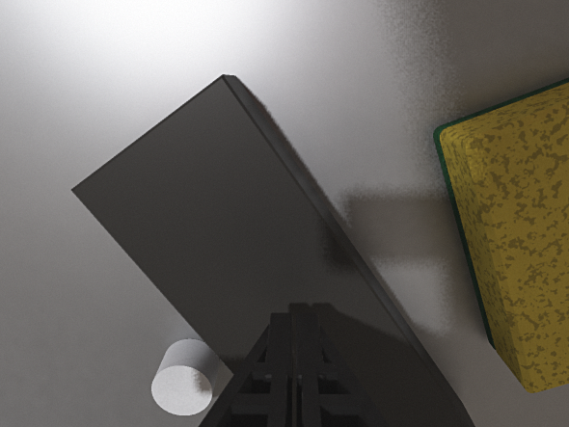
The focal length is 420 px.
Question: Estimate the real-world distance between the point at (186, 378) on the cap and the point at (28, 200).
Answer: About 91 mm, straight-line.

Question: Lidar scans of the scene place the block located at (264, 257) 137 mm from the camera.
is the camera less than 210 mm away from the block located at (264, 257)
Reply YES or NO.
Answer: YES

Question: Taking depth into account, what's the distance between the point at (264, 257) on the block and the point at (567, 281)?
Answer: It comes to 101 mm.

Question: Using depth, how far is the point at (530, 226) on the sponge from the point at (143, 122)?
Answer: It comes to 139 mm.

